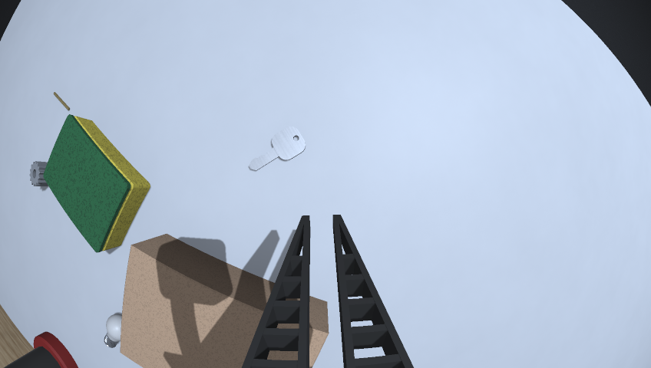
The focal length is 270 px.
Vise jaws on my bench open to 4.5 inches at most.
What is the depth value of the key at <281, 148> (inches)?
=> 7.2 inches.
